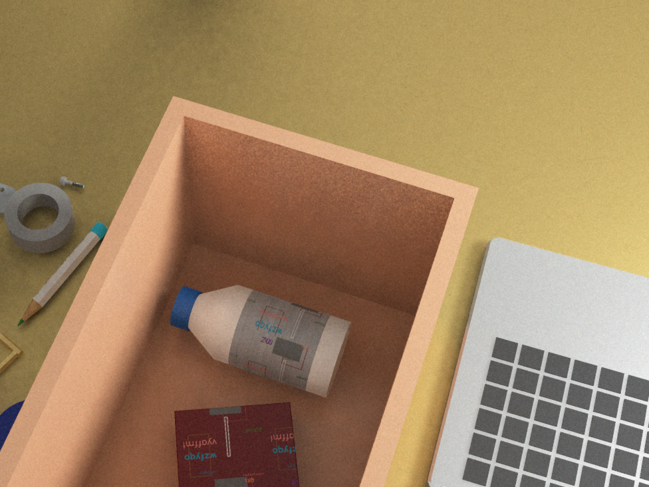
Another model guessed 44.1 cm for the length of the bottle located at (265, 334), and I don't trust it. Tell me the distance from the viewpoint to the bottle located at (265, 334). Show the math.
True size ≈ 12.4 cm
Edges: (173, 304), (340, 360)
Apparent size = √((340 - 173)² + (360 - 304)²) = 176 px
Focal length ≈ 1090 px
Depth = focal length · true size / apparent size = 1090 · 12.4 / 176 = 76.8 cm
